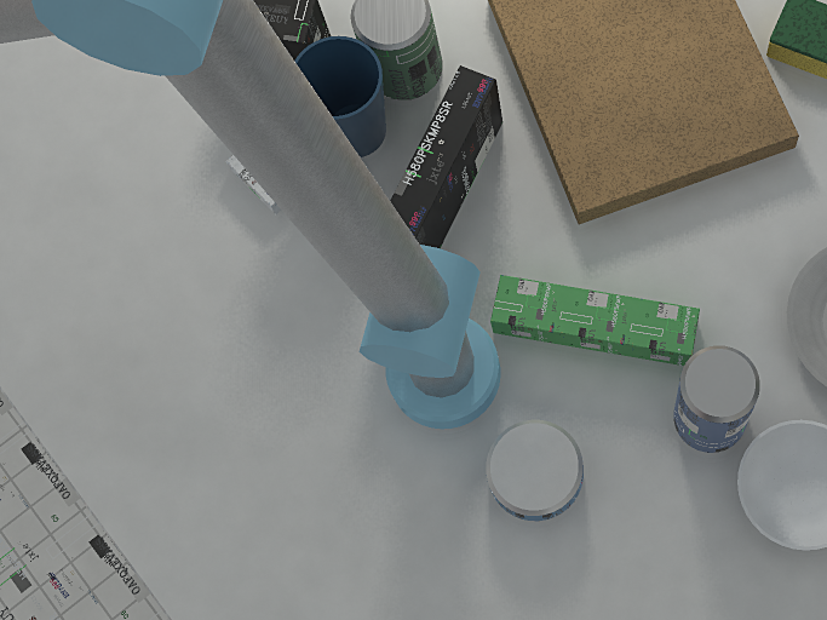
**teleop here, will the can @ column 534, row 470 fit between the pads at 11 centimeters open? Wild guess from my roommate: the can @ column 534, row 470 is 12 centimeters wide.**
Yes

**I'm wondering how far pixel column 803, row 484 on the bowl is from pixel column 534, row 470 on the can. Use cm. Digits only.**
24

